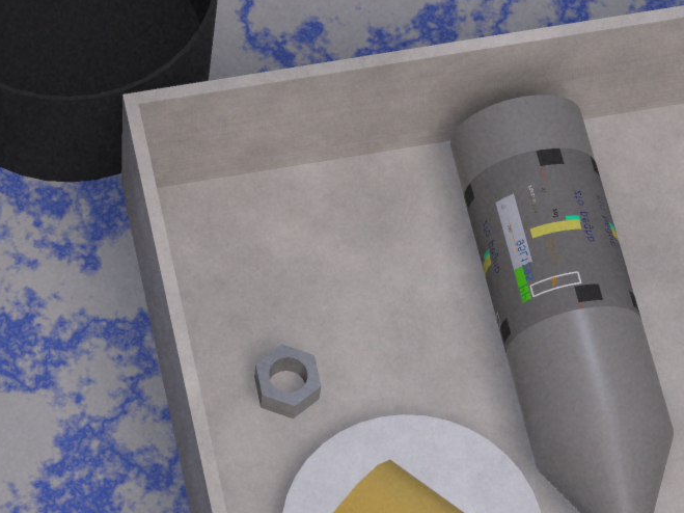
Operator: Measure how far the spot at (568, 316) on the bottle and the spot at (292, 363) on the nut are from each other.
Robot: 0.18 metres
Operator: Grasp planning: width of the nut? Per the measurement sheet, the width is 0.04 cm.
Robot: That 0.04 cm doesn't fit this picture. I'd estimate 0.04 metres.
